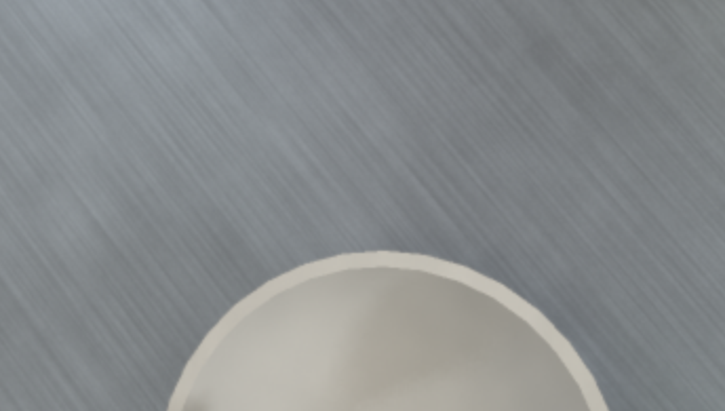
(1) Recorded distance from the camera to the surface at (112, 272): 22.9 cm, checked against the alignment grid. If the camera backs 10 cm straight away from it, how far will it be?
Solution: 32.9 cm
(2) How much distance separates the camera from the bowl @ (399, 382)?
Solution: 20.8 cm
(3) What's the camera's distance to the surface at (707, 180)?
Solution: 20.2 cm
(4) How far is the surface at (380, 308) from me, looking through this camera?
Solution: 20.2 cm
